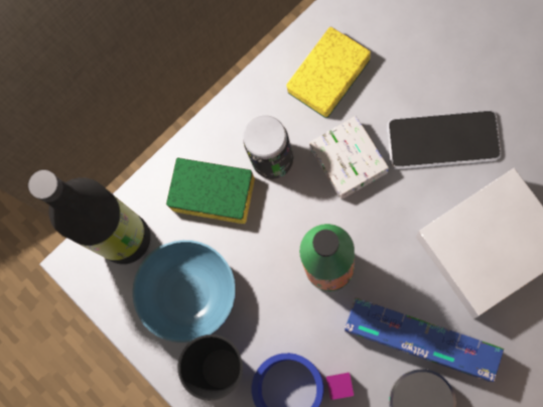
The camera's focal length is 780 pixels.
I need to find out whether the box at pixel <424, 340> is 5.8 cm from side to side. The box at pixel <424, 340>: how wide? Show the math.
Distance ≈ 101.4 cm
Edges: (418, 357), (430, 324)
Size in the image = sqrt((430 - 418)^2 + (357 - 324)^2) = 35 px
Real size = distance * size in the image / focal length = 101.4 * 35 / 780 = 4.5 cm
